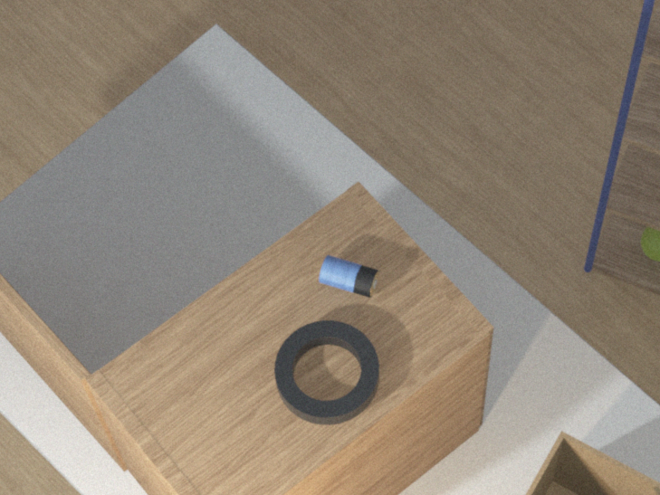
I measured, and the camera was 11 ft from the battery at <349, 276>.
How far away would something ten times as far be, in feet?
110 ft
